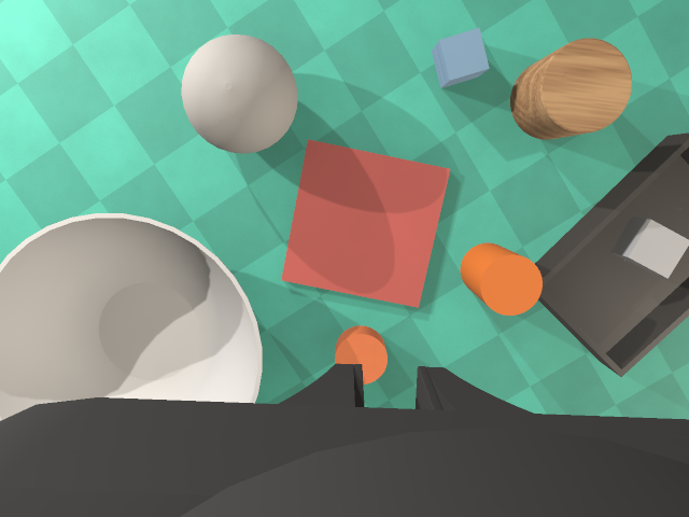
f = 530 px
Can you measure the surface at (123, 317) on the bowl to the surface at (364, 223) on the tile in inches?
Straight line: 7.7 inches.
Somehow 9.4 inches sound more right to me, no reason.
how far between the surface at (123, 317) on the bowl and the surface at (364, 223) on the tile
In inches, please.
Somewhere around 7.7 inches.
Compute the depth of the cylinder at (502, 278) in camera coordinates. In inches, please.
Around 13.5 inches.
